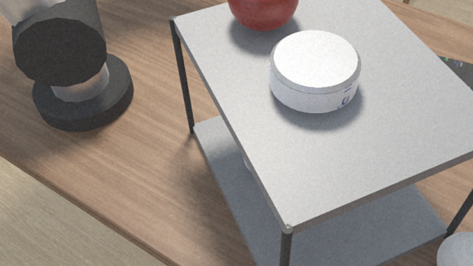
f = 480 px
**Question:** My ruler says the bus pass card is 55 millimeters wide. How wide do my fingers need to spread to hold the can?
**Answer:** My estimate is 82 millimeters.

